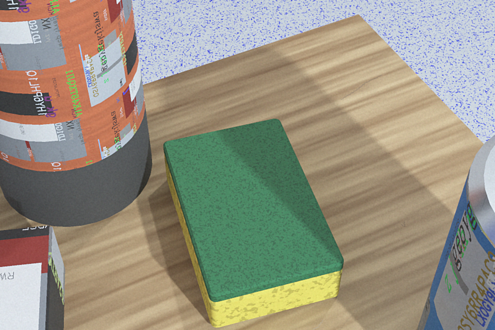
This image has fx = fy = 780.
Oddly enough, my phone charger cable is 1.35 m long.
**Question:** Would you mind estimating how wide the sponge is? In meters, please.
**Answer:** approx. 0.06m

